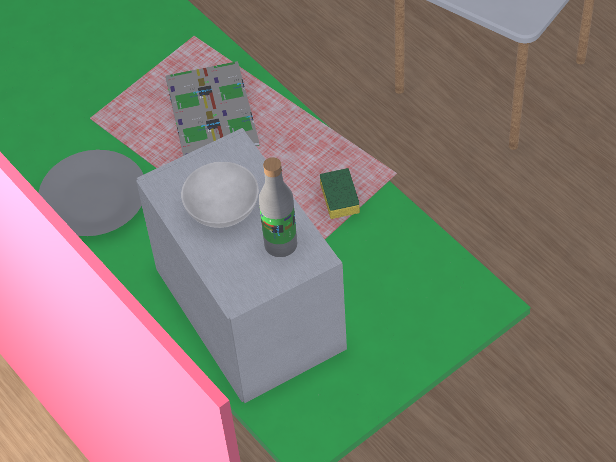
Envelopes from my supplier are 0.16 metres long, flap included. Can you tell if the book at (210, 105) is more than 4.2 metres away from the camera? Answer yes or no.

No.

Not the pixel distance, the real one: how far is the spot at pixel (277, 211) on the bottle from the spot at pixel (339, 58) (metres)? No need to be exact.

Around 1.9 metres, point to point.

